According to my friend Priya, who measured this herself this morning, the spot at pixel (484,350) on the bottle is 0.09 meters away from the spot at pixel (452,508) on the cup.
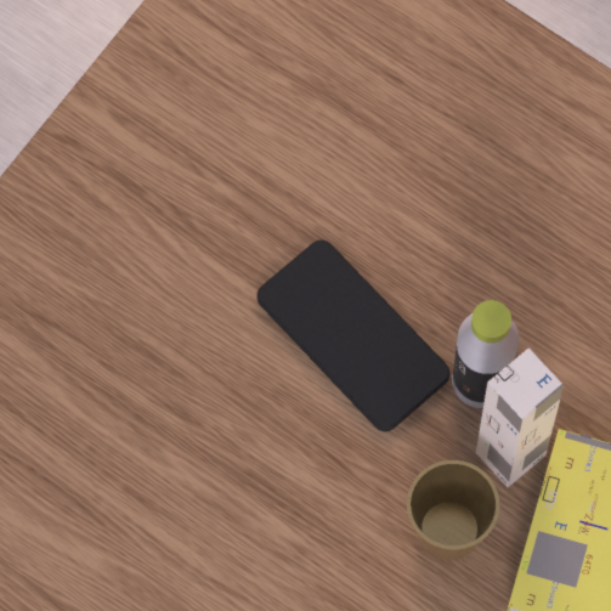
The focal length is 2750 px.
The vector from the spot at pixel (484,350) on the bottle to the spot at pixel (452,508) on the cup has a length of 0.09 meters.
